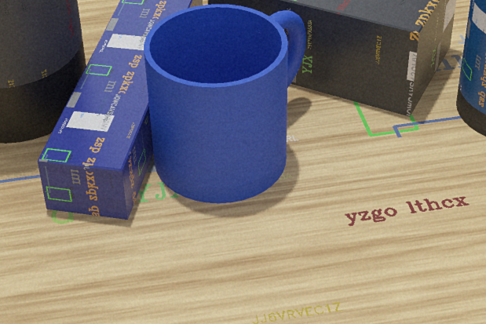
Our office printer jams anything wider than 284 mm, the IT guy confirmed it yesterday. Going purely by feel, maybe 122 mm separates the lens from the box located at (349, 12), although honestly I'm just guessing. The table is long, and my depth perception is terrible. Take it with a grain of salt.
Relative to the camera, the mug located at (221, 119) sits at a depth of 502 mm.
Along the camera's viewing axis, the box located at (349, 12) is 567 mm out.
